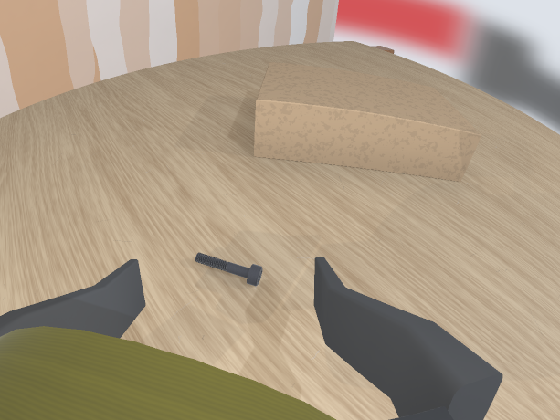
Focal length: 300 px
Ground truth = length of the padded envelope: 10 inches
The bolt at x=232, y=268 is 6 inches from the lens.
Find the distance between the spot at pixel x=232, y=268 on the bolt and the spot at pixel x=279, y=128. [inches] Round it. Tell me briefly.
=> It comes to 5 inches.
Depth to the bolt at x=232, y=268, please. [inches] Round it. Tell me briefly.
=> I'll go with the given 6 inches.
